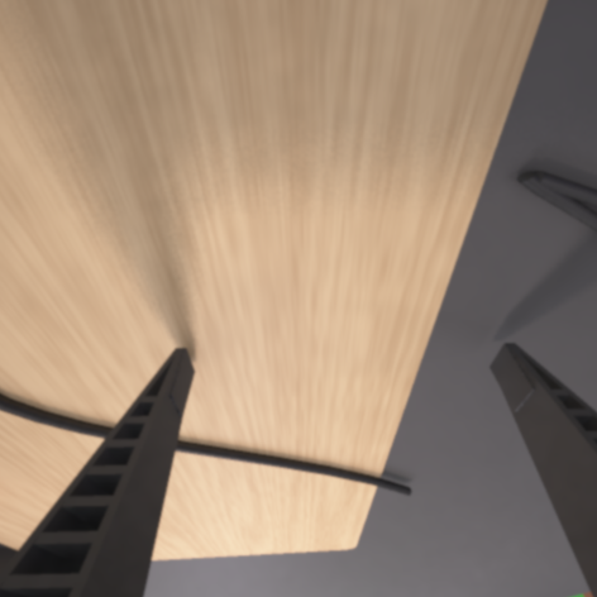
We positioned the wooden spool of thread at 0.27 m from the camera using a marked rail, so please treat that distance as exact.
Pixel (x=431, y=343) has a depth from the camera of 0.12 m.
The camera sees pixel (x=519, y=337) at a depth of 0.12 m.
